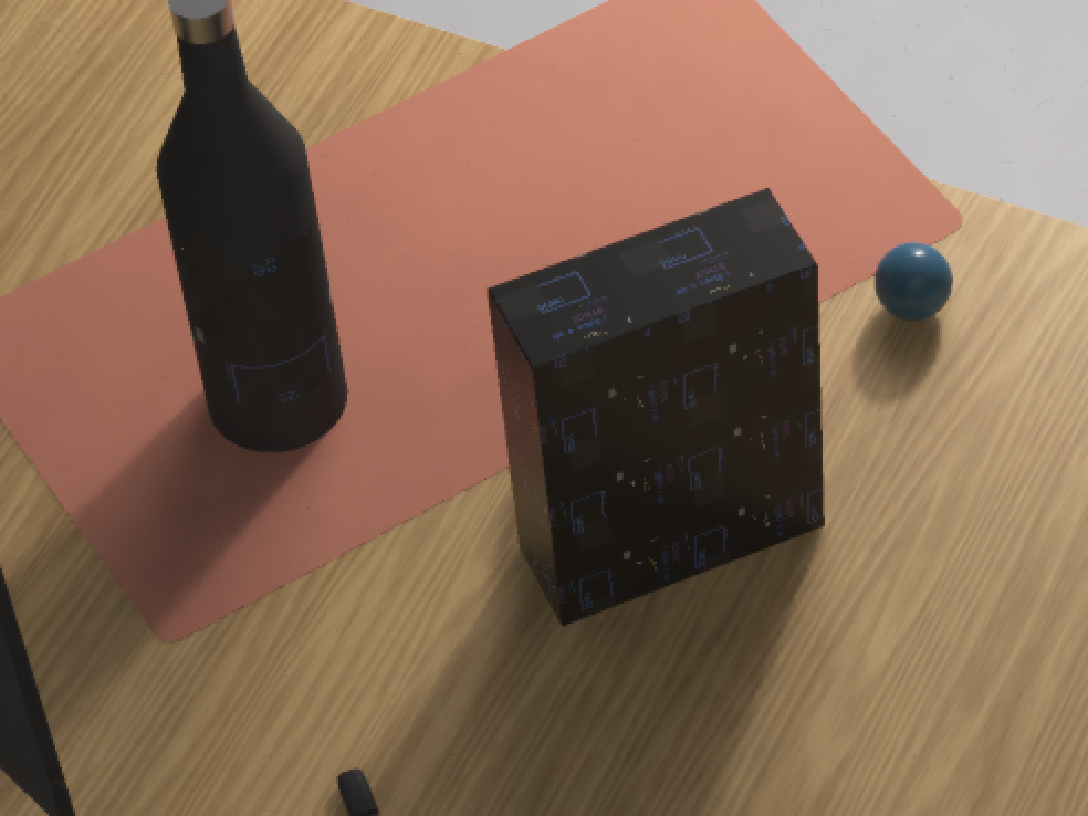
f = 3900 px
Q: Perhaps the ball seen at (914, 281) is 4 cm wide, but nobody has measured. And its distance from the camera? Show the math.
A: Physical span ≈ 4.2 cm
Edge pixels: (886, 309), (940, 254)
Span in pixels = √((940 − 886)² + (309 − 254)²) = 77 px
Depth = focal length × physical span / span in pixels = 3900 × 4.2 / 77 = 212.7 cm
